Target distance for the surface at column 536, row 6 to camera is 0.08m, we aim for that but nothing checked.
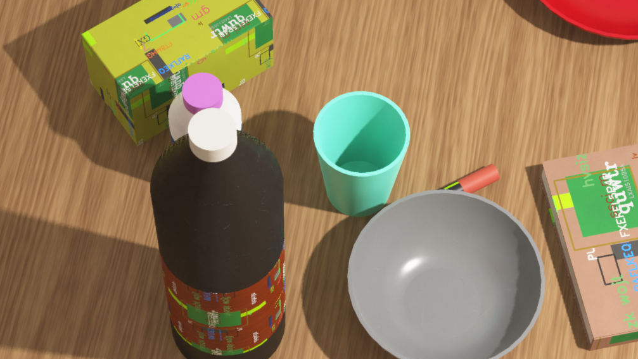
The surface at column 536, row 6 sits 1.6m from the camera.
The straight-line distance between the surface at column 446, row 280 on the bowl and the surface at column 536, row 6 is 0.27m.
